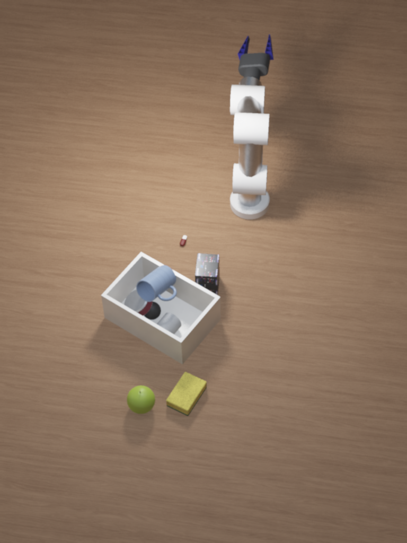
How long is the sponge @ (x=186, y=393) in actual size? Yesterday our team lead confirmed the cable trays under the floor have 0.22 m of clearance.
approx. 0.12 m
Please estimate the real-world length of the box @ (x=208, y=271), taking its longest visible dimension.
approx. 0.11 m
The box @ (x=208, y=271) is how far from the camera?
approx. 4.11 m
